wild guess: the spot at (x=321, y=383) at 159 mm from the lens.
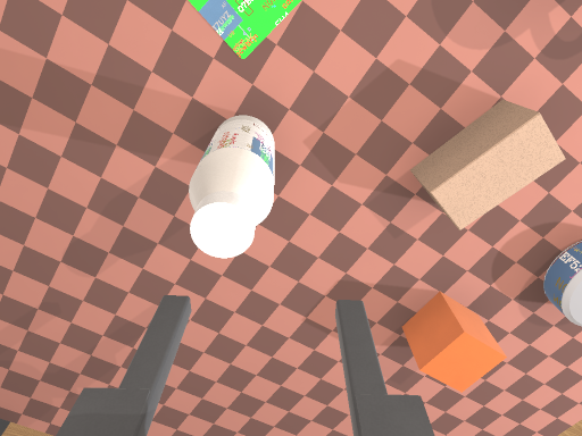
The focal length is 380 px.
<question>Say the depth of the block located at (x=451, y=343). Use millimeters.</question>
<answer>332 mm</answer>
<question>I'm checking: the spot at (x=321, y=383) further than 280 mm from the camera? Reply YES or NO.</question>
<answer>YES</answer>
